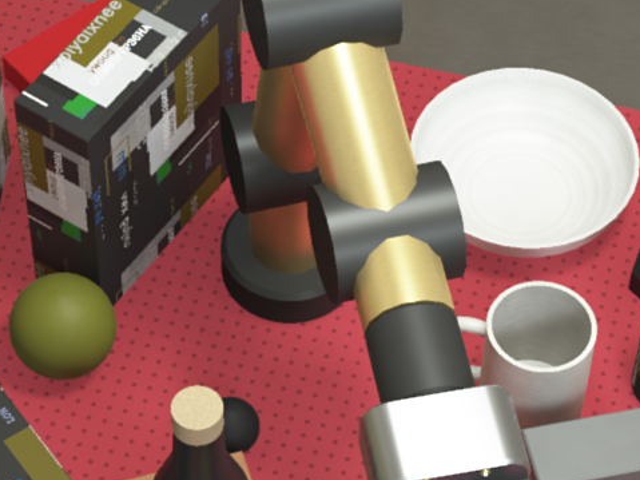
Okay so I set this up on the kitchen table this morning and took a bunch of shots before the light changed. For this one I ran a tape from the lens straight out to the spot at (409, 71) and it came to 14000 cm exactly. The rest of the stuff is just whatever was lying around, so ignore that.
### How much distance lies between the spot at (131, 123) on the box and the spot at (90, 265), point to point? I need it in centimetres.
12 cm.

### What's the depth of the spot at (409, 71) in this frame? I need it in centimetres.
About 191 cm, going by the photo. Is 14000 cm a typo?

